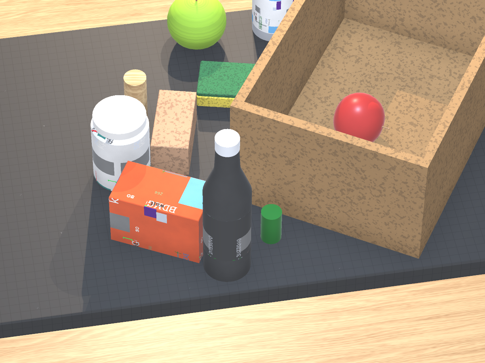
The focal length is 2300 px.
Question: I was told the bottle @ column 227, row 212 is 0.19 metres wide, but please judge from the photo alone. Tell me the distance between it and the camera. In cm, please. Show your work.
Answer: Real span ≈ 5.9 cm
Opposite edges: (202, 205), (251, 205)
Span in the image = 251 - 202 = 49 px
Distance from the camera = focal length × real span / span in the image = 2300 × 5.9 / 49 = 276.9 cm
